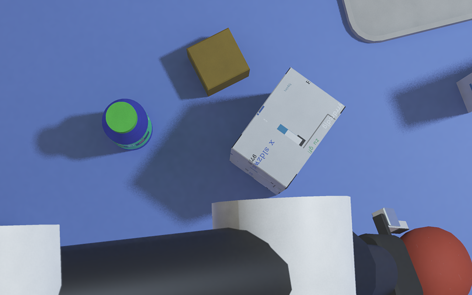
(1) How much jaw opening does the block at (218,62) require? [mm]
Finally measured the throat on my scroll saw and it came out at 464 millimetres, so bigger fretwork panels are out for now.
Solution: about 52 millimetres
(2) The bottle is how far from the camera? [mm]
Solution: about 949 millimetres
